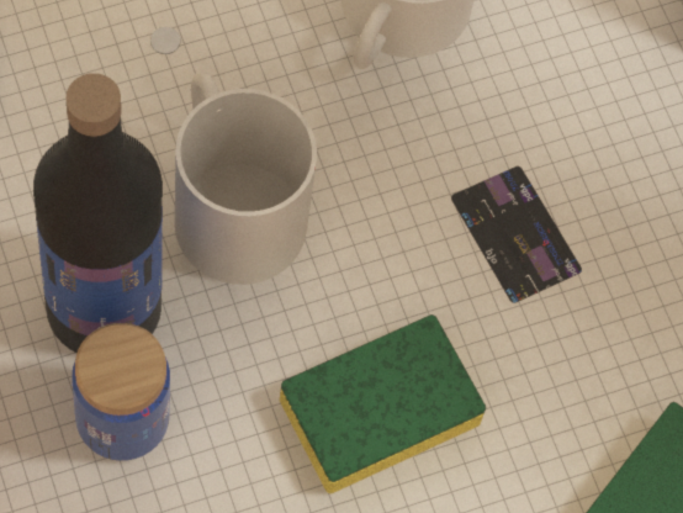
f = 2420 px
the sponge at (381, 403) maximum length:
0.11 m
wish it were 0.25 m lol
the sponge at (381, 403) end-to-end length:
0.11 m
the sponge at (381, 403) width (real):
0.08 m
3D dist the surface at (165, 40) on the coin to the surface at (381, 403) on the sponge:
0.31 m
